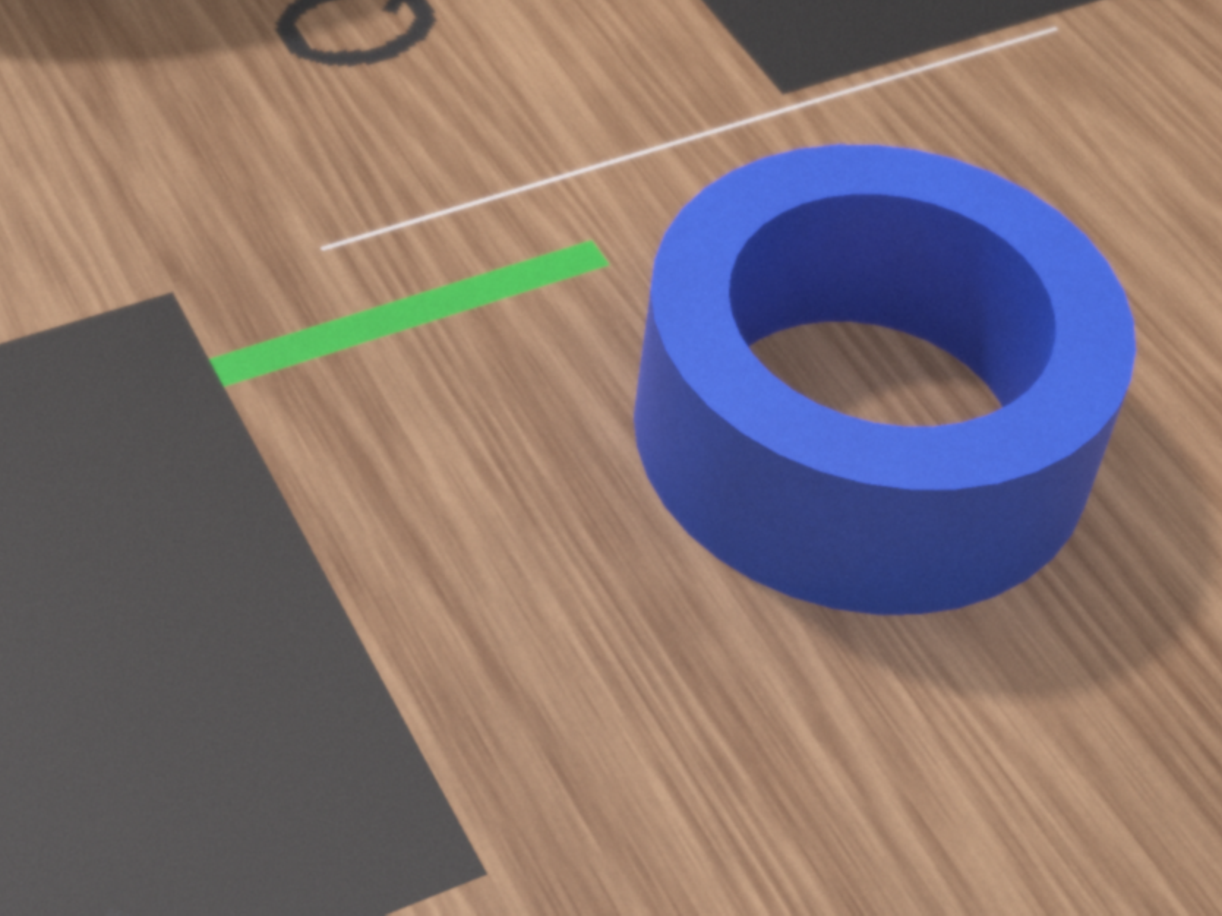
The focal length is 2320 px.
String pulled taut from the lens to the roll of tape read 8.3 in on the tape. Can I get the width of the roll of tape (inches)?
1.8 in

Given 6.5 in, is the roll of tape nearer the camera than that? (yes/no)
no

